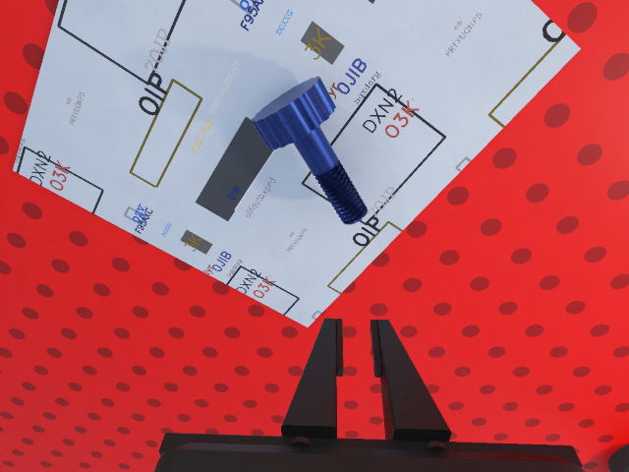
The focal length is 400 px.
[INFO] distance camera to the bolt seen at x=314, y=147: 24.2 cm
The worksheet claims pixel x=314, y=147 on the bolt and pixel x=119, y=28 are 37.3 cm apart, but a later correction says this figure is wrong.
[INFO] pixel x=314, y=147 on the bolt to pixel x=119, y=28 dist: 13.9 cm
